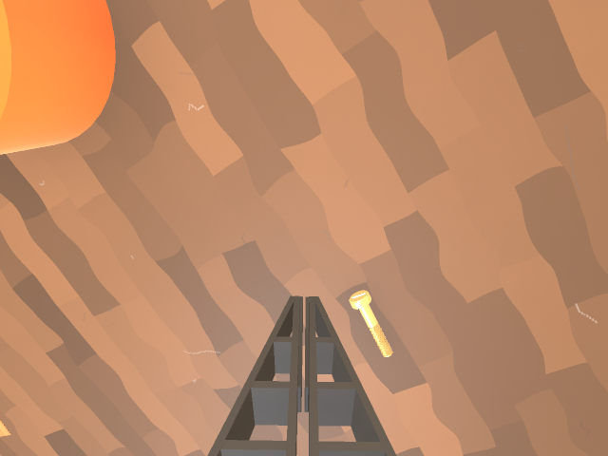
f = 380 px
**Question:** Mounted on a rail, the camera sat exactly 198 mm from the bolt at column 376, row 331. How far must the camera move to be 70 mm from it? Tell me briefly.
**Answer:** That would be 128 mm.

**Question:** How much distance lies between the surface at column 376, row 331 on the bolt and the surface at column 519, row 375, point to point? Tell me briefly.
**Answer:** It comes to 80 mm.

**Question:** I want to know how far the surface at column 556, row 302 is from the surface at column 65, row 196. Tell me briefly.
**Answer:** It comes to 265 mm.

